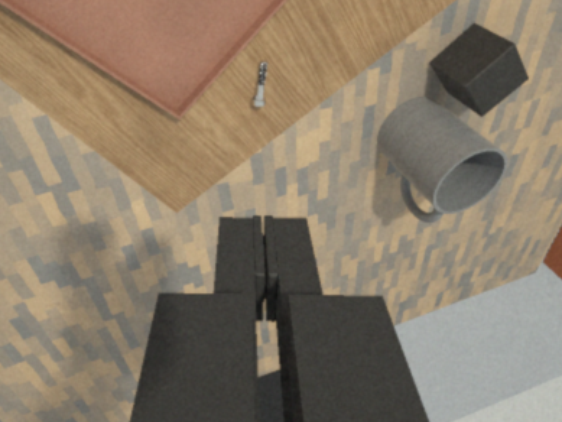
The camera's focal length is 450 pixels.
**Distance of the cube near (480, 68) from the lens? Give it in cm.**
Depth: 38.2 centimeters.

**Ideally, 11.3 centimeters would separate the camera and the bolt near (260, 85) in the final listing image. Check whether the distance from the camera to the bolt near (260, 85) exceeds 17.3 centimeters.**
Yes.

